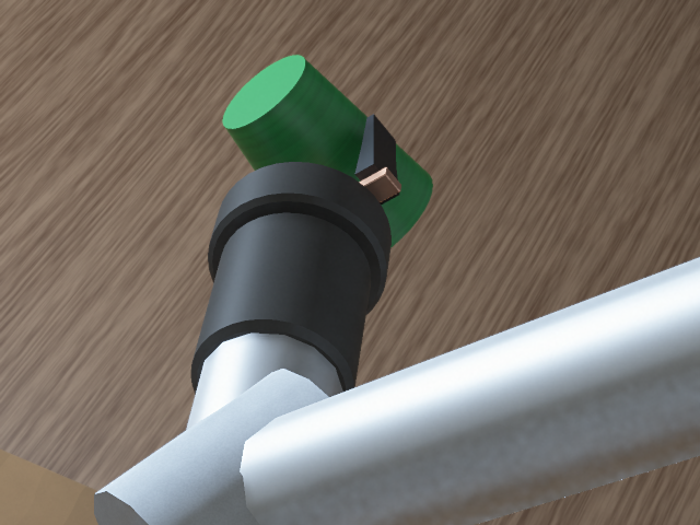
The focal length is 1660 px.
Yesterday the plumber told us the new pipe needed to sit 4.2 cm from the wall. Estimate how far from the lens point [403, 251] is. 252.7 cm
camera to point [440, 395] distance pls 53.7 cm
